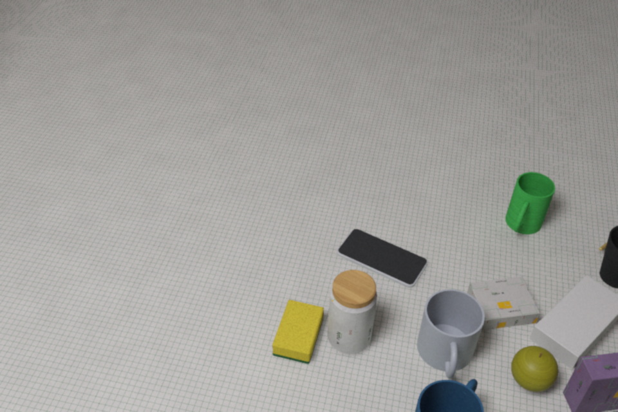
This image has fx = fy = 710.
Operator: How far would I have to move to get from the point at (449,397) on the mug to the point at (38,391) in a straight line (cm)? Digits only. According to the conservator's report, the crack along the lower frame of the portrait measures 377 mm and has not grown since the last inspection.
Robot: 60.3
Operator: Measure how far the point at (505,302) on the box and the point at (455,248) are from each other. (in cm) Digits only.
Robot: 15.7
